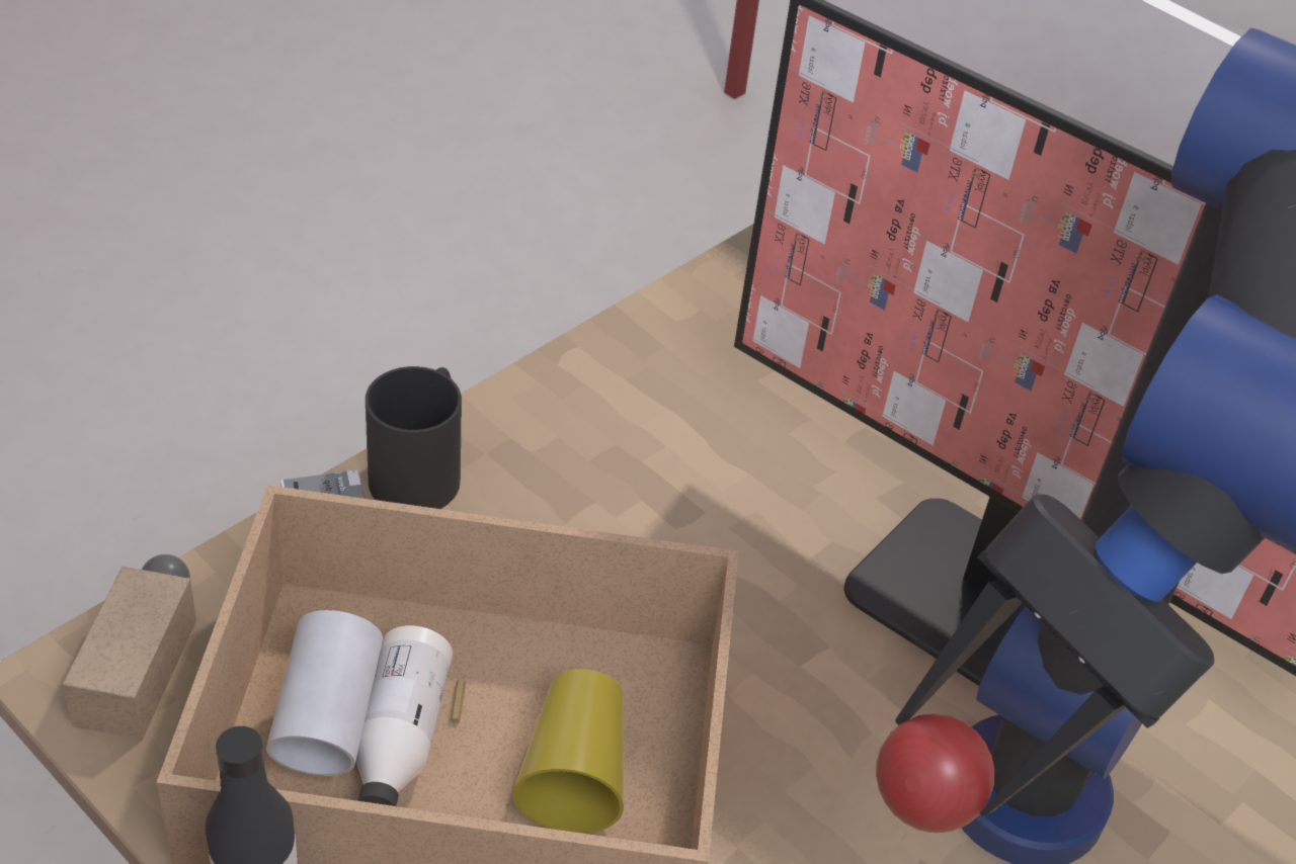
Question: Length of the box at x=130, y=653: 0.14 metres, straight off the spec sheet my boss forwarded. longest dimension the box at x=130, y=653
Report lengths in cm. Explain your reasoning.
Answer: Physical span ≈ 14.0 cm (as stated)
No estimate is needed, so the answer is 14.0 cm.
